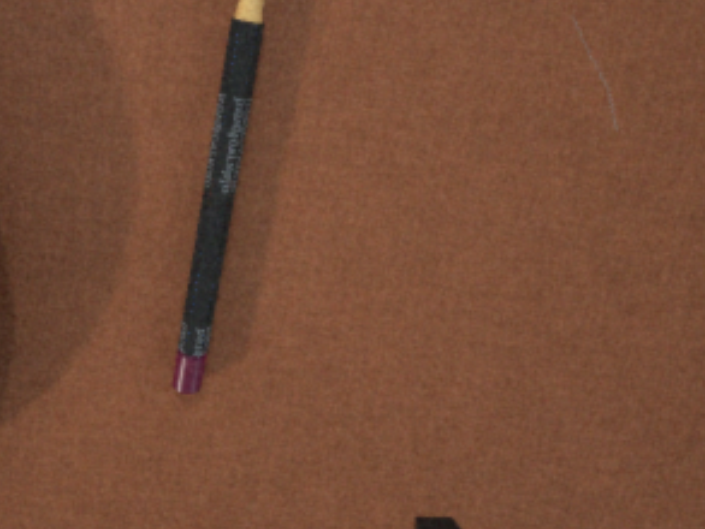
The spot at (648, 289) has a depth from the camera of 24 cm.
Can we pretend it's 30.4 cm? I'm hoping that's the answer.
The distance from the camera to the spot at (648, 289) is 24 cm.
